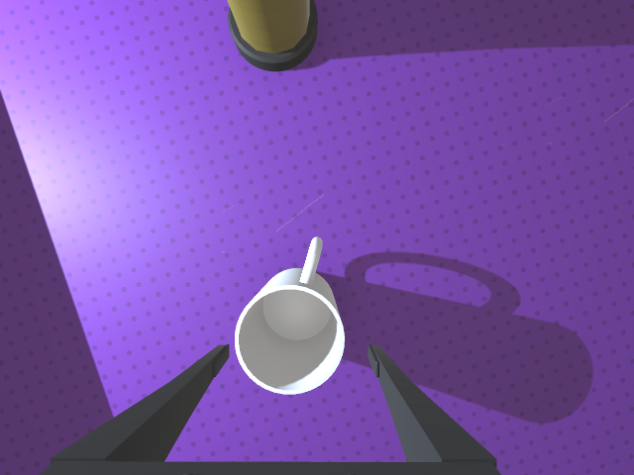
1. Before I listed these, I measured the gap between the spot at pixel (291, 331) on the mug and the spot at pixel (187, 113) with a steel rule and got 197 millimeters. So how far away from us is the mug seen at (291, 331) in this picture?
~263 millimeters.
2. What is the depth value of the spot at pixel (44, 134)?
~262 millimeters.
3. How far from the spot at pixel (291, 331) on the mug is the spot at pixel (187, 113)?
197 millimeters.
